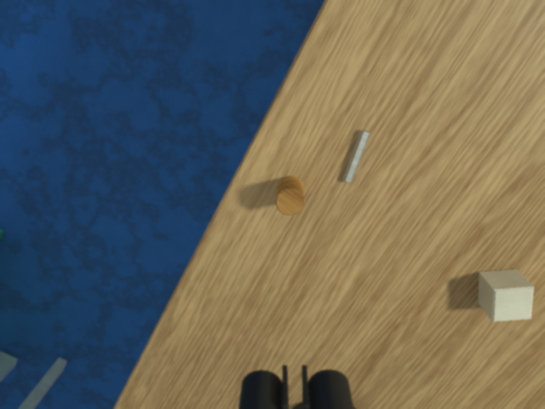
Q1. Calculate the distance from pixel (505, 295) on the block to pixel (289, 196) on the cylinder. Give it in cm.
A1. about 20 cm

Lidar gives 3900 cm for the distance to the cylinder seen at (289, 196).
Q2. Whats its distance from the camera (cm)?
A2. That 3900 cm doesn't fit this picture. I'd estimate 32.1 cm.

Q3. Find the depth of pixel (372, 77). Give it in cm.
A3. about 32.2 cm

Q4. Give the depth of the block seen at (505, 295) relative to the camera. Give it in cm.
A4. about 34.4 cm

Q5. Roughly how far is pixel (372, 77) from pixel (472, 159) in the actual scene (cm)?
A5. about 10.8 cm

